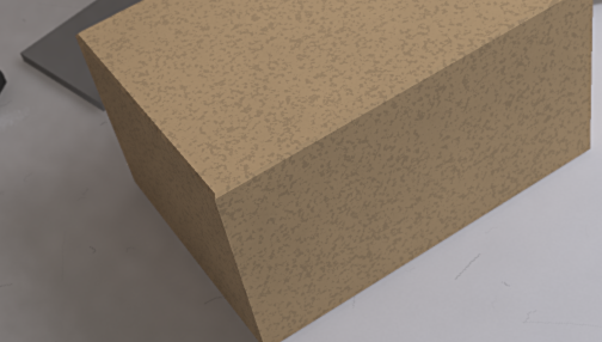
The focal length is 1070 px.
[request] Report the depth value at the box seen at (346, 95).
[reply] 266 mm
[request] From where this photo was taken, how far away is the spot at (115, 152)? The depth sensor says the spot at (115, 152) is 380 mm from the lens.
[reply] 380 mm
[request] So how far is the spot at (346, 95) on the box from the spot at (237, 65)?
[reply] 35 mm
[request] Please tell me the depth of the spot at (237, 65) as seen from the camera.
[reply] 296 mm
